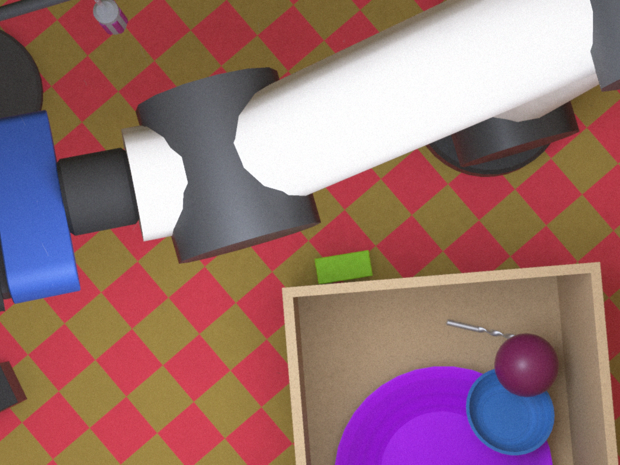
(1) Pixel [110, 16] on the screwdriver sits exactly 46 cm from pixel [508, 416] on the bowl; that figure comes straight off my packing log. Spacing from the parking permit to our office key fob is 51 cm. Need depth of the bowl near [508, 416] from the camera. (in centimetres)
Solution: 112 cm
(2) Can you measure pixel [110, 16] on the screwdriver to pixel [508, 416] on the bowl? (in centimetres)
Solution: 46 cm
